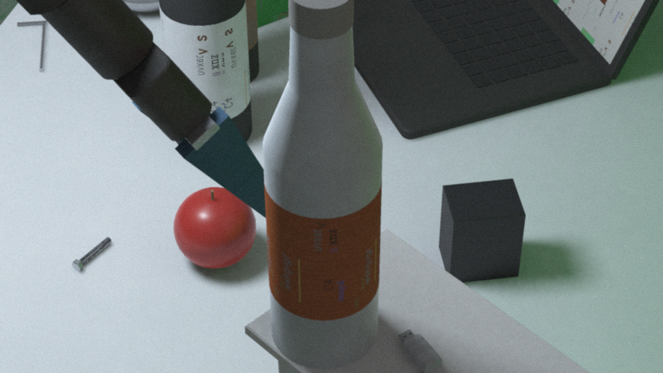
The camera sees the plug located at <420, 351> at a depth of 794 mm.
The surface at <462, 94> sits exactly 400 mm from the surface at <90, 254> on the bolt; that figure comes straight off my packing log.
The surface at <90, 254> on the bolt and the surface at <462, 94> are 400 mm apart.
